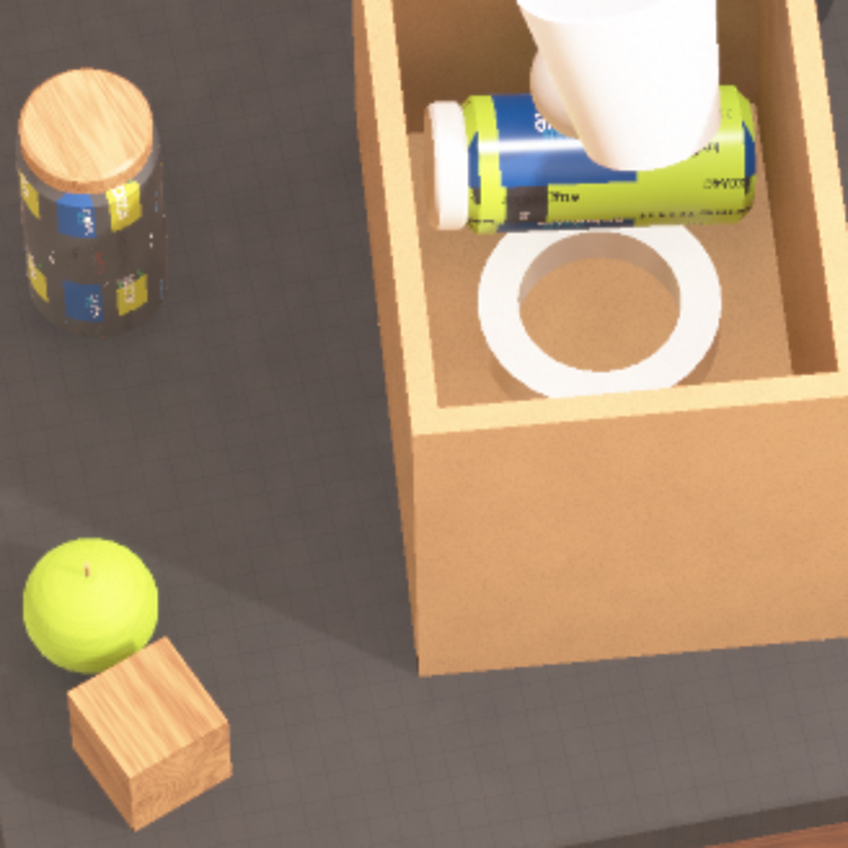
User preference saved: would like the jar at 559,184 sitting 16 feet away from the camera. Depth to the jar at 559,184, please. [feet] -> 13.4 feet.
